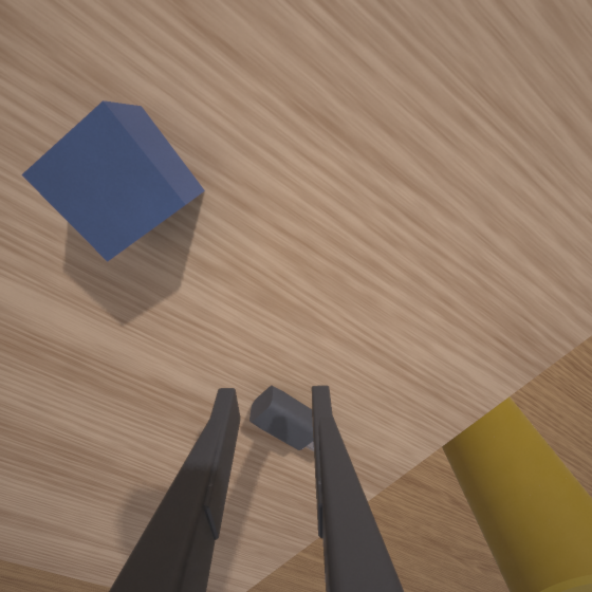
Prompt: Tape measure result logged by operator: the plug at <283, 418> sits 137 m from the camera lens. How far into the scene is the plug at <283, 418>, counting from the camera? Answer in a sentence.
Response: That 137 m doesn't fit this picture. I'd estimate 137 millimetres.

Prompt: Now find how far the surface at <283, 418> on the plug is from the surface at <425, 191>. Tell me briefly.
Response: About 104 millimetres, straight-line.

